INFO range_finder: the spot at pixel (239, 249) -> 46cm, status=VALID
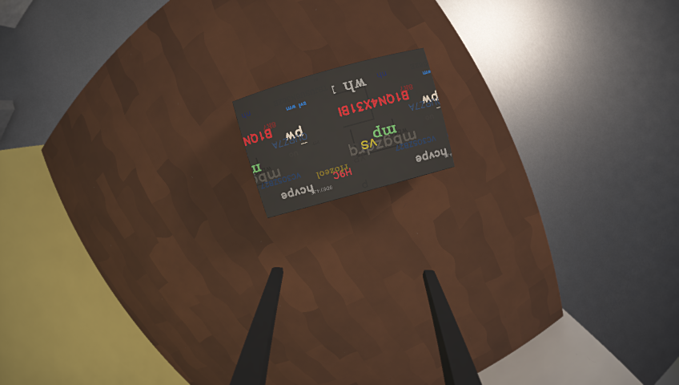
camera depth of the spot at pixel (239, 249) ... 46cm
